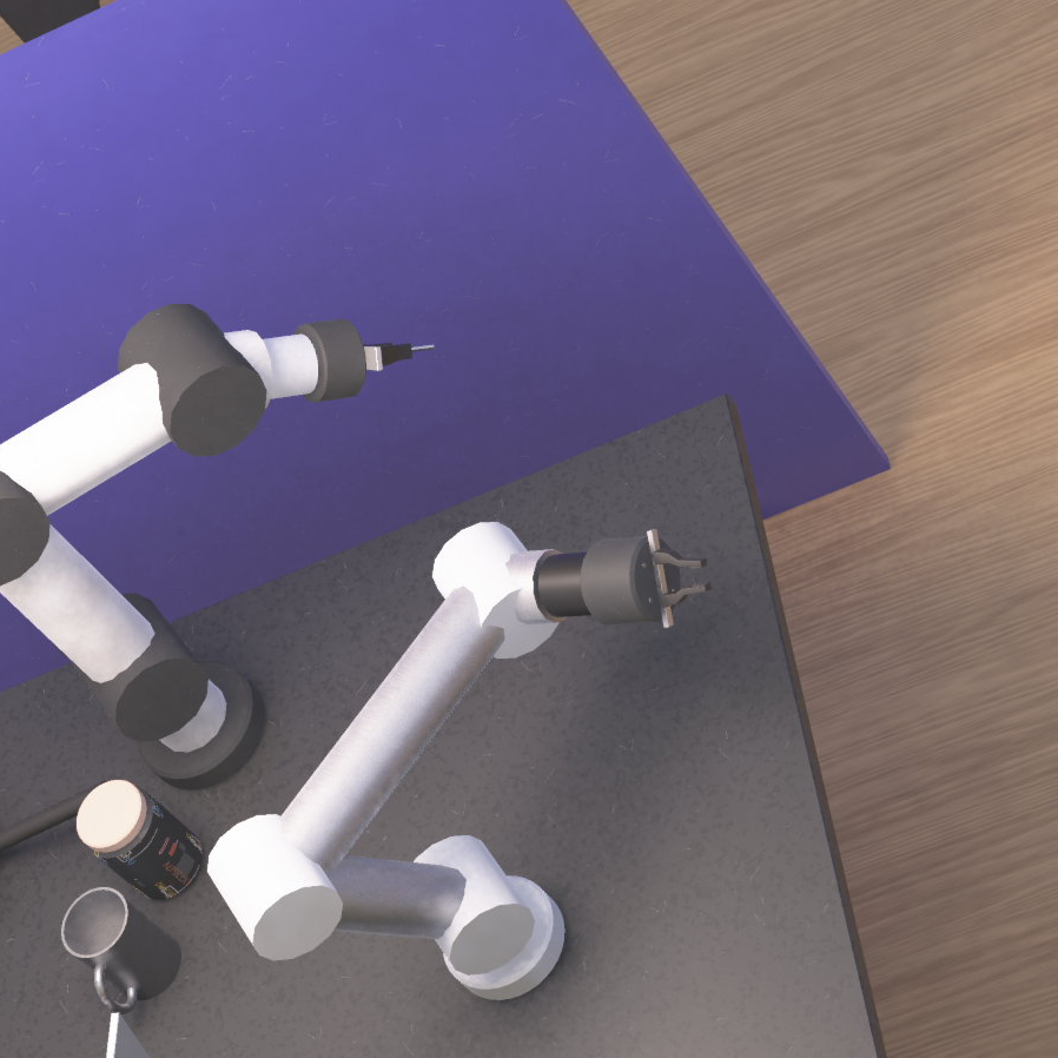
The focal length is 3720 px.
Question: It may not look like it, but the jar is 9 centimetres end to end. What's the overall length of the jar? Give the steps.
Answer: True size = 9.0 cm, as given
There's nothing to calculate: the length is 9.0 cm.
